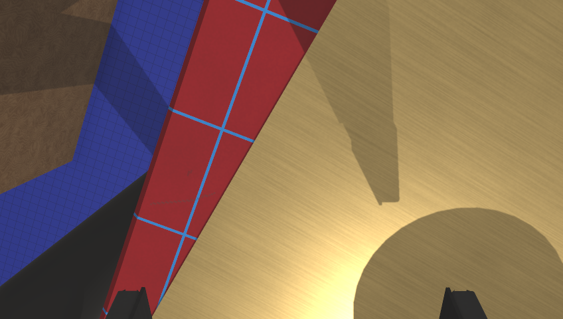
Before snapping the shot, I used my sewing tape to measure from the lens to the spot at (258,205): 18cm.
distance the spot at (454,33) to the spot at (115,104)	116cm
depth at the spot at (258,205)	18cm
